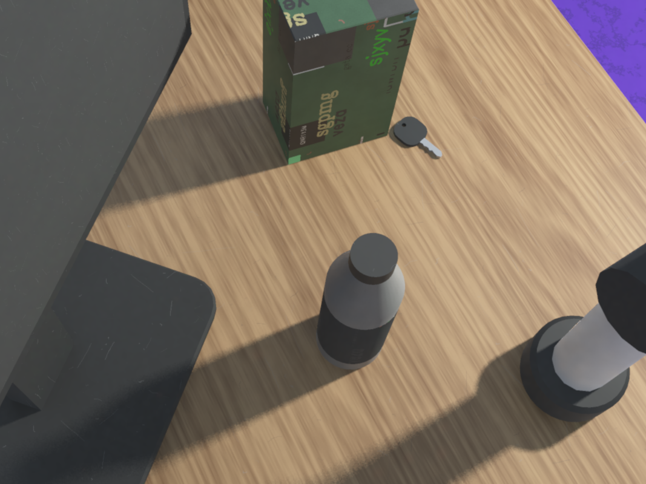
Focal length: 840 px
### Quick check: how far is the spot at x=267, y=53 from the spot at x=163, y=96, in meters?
Roughly 0.13 m

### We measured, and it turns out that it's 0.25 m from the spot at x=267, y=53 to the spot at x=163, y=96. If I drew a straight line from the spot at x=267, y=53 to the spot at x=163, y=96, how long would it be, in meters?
0.25 m

